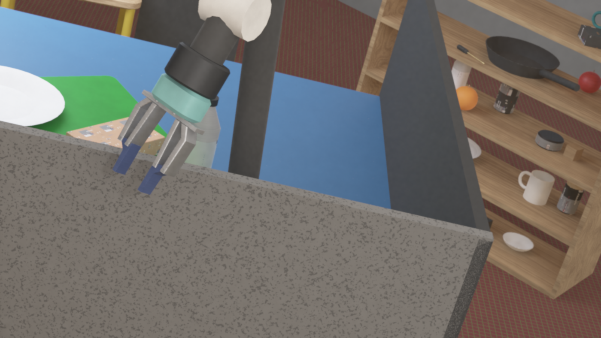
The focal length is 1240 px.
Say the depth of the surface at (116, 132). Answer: 2.34 meters.
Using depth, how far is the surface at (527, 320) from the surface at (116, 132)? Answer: 1.74 meters.
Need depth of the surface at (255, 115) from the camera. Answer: 1.75 meters.
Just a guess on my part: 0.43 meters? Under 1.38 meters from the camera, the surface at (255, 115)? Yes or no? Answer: No.
